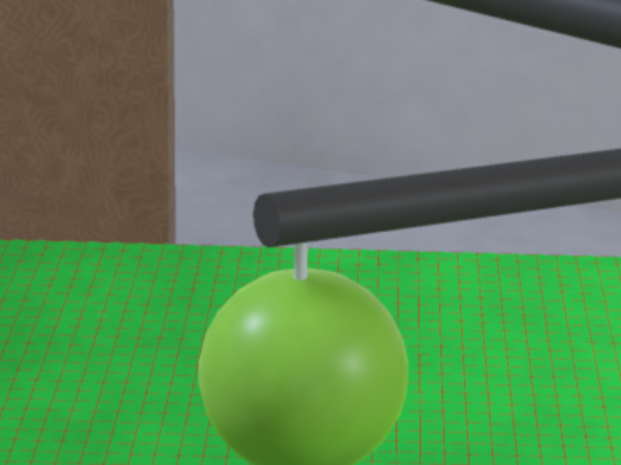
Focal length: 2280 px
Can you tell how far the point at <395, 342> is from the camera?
It's 0.458m away.
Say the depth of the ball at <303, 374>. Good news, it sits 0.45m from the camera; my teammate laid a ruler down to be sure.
It's 0.45m, as stated.
